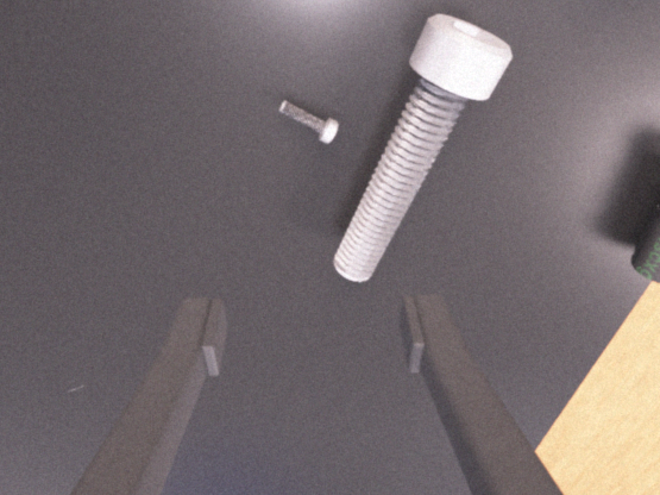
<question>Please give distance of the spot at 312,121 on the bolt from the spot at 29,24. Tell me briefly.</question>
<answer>It comes to 10.9 centimeters.</answer>
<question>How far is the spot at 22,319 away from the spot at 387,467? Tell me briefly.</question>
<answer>Just about 28.5 centimeters.</answer>
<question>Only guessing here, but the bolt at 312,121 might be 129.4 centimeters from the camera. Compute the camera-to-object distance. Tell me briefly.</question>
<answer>It's roughly 19 centimeters from the lens.</answer>
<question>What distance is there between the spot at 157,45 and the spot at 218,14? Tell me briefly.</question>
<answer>I'd say 2.6 centimeters.</answer>
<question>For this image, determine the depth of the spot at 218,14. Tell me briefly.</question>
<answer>17.1 centimeters or so.</answer>
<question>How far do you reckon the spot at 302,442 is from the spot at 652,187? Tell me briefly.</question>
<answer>Straight line: 27.7 centimeters.</answer>
